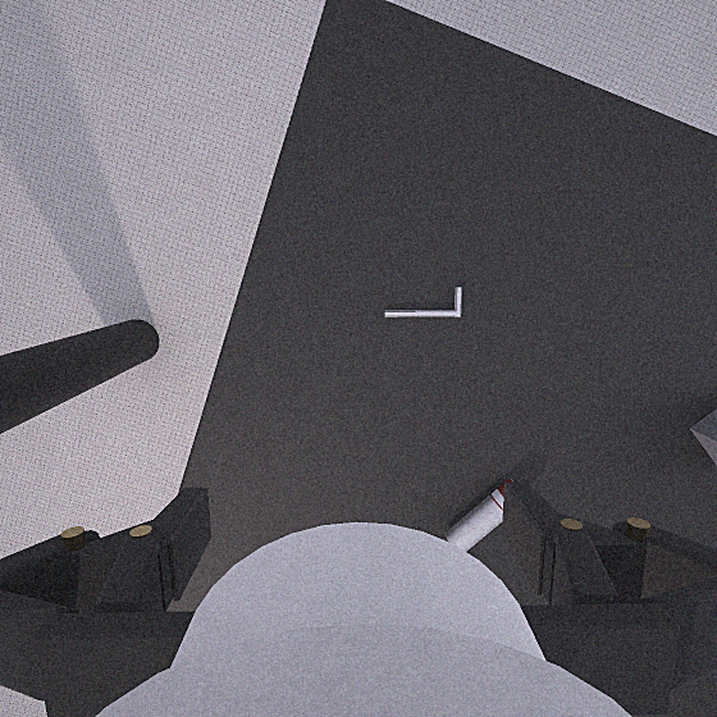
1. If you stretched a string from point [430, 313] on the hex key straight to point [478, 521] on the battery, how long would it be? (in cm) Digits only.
16.8
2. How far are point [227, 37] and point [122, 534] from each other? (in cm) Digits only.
103
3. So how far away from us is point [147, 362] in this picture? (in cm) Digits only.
101.6
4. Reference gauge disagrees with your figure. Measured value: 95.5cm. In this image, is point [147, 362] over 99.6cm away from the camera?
No.
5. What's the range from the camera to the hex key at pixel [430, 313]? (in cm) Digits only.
33.9
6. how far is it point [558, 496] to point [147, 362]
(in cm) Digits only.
82.1
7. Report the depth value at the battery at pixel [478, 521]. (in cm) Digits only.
35.7
